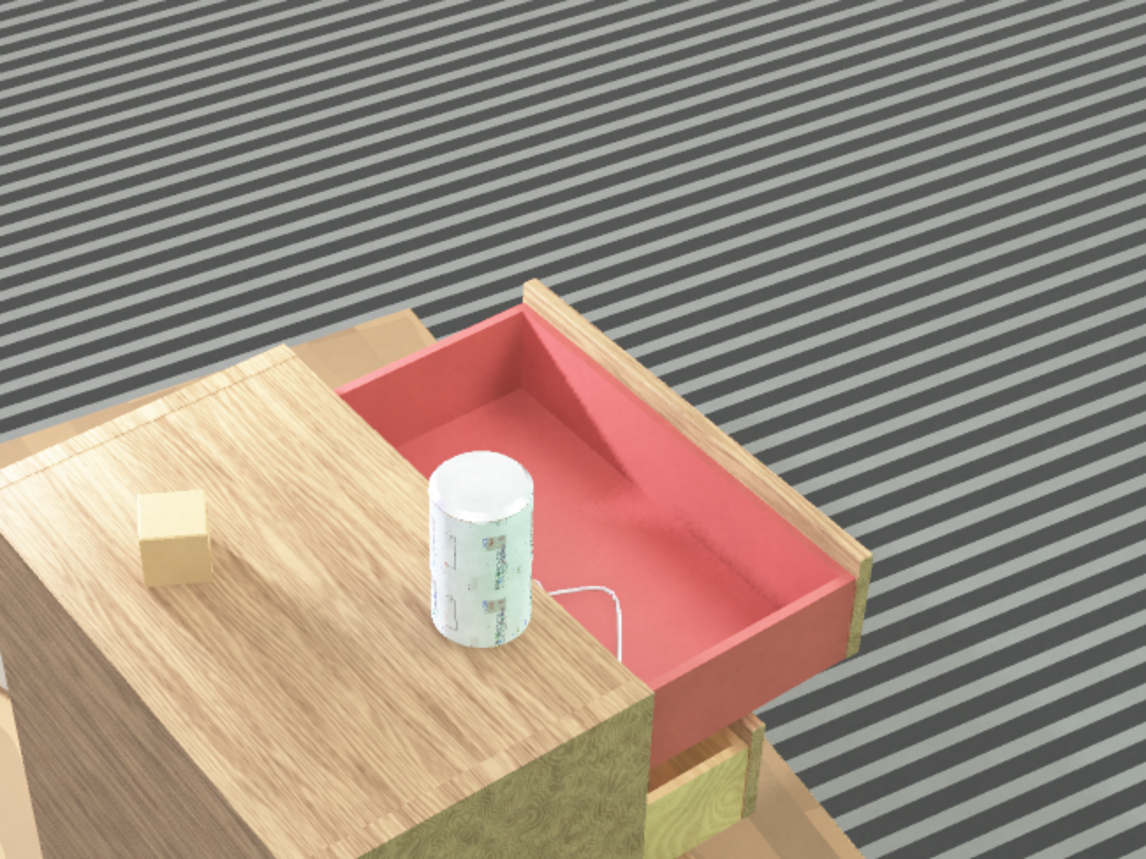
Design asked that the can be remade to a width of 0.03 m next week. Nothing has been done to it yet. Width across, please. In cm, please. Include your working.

Depth ≈ 153.2 cm
Edges: (430, 549), (530, 549)
Size in pixels = 530 - 430 = 100 px
Focal length ≈ 2410 px
True size = depth × size in pixels / focal length = 153.2 × 100 / 2410 = 6.4 cm
